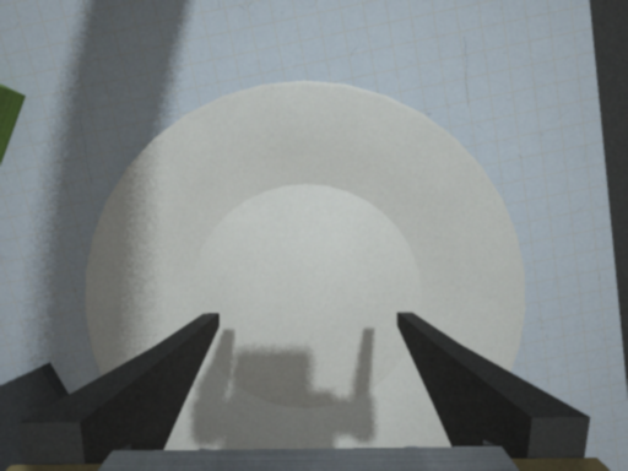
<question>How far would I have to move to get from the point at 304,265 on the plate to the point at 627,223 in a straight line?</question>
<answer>104.1 cm</answer>
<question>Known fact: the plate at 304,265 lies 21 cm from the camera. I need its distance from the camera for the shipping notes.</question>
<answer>21 cm</answer>
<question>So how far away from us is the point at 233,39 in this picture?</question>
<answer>19.8 cm</answer>
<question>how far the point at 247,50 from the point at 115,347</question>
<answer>20.1 cm</answer>
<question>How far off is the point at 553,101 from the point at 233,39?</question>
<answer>20.4 cm</answer>
